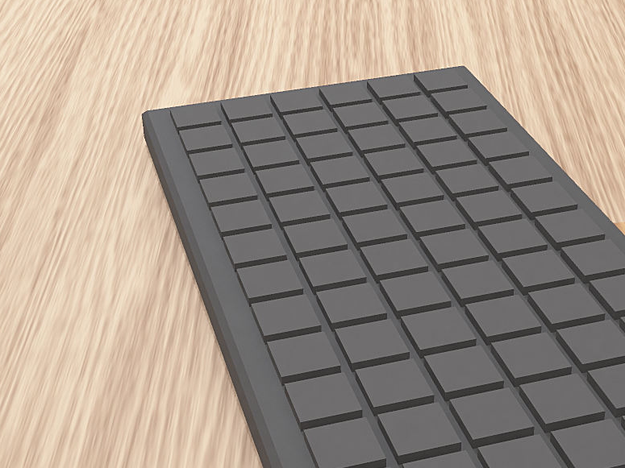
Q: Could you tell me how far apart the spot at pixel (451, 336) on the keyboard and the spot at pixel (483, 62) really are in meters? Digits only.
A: 0.223
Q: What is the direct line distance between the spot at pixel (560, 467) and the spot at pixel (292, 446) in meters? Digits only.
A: 0.065
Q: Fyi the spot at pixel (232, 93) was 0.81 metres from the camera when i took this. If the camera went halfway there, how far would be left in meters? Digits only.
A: 0.405
